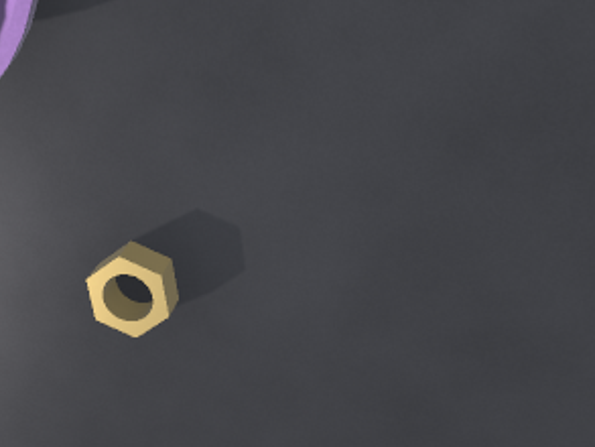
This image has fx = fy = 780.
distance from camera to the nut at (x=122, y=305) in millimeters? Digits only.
196

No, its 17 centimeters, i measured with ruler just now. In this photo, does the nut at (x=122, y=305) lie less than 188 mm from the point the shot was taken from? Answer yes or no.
Yes

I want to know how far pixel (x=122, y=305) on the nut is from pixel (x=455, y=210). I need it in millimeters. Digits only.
73

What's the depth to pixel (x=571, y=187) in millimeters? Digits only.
154

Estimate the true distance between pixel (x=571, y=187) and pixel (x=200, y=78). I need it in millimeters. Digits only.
74

